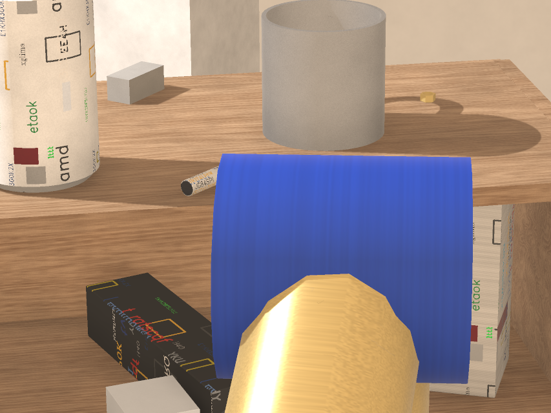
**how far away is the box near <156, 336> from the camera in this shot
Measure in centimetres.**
Around 136.8 cm

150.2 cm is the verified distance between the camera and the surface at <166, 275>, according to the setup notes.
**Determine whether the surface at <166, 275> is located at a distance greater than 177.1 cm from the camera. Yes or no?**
No

